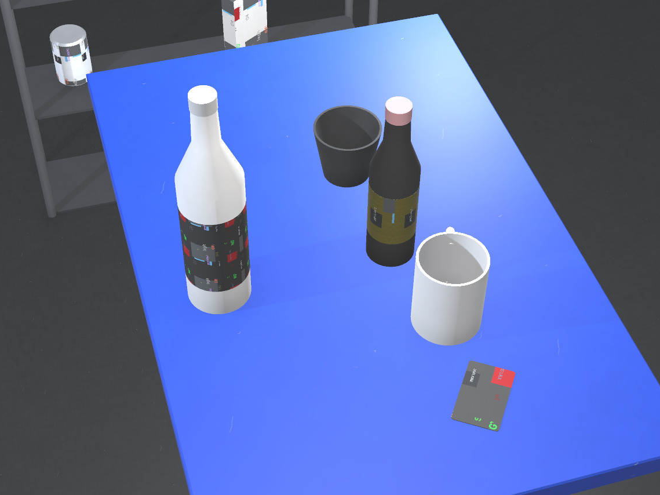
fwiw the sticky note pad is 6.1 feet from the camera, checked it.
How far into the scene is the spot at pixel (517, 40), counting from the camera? 10.2 feet
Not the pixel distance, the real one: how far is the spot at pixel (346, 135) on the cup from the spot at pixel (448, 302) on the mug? 1.1 feet
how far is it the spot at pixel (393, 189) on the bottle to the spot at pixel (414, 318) 0.5 feet
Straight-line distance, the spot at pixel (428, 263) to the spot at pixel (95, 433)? 3.6 feet
